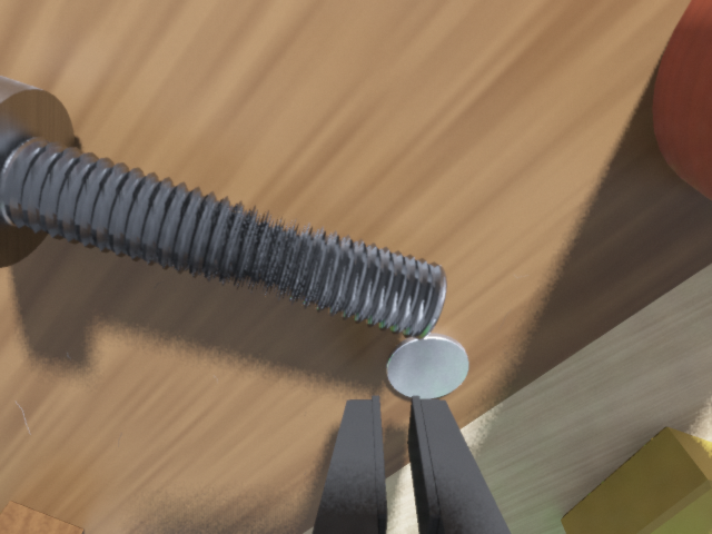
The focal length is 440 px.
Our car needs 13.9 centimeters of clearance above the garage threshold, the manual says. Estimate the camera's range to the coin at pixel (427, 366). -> The coin at pixel (427, 366) sits about 11.3 centimeters away.
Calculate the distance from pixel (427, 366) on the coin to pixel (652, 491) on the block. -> I'd say 7.7 centimeters.
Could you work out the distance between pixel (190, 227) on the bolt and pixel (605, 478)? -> The distance is about 14.7 centimeters.
